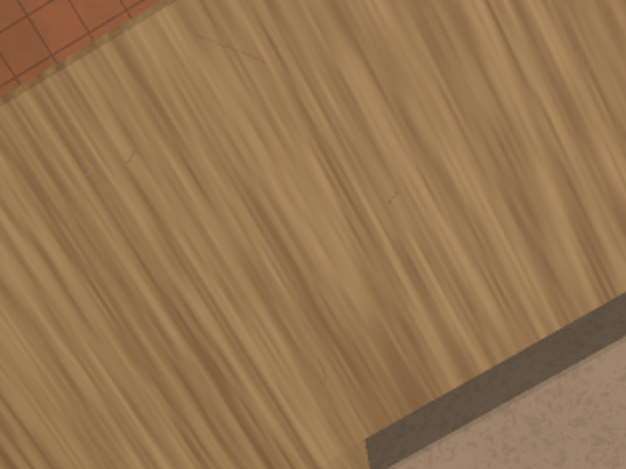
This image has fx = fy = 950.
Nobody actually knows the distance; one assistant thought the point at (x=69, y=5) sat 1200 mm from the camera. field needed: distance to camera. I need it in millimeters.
1037
